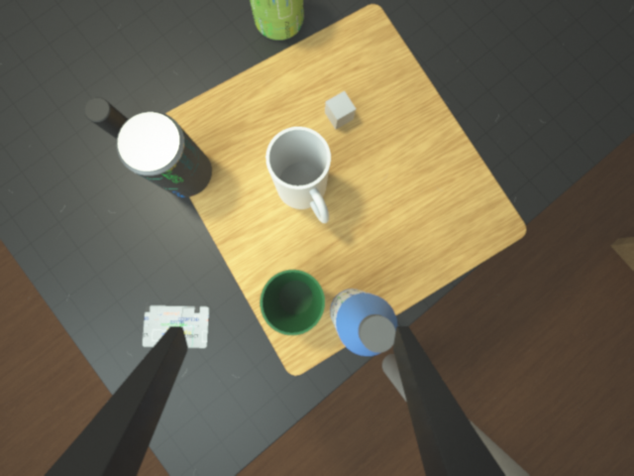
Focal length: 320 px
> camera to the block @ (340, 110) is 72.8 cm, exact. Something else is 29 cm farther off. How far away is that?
101.8 cm
